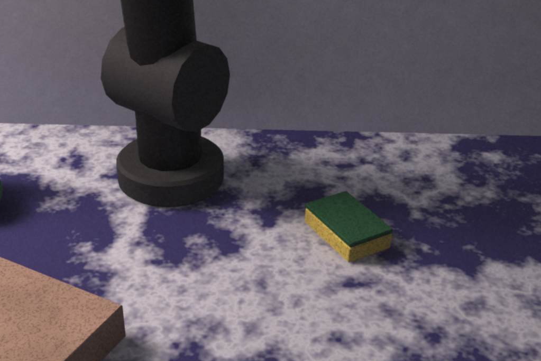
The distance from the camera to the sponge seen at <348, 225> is 778 mm.
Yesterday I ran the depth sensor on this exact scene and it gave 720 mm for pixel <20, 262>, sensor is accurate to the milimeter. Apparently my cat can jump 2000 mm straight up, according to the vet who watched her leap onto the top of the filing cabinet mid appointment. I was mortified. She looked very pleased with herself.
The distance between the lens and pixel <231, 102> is 958 mm.
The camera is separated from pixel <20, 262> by 720 mm.
